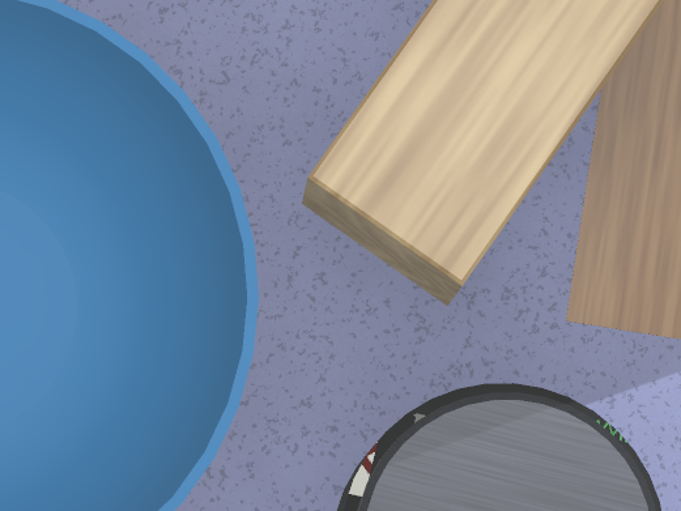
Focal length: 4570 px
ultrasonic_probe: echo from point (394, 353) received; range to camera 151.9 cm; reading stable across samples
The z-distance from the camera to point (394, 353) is 151.9 cm.
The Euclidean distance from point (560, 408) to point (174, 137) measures 17.1 cm.
